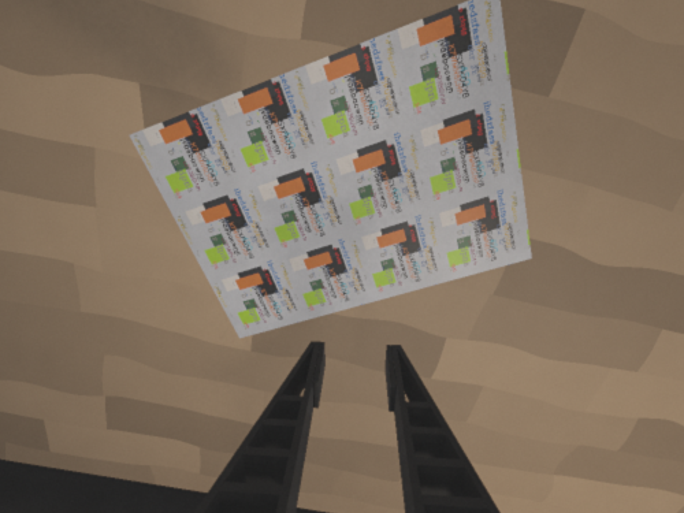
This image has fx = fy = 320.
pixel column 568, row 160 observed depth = 259 mm
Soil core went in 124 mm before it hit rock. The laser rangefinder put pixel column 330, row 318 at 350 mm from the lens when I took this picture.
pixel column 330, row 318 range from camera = 350 mm
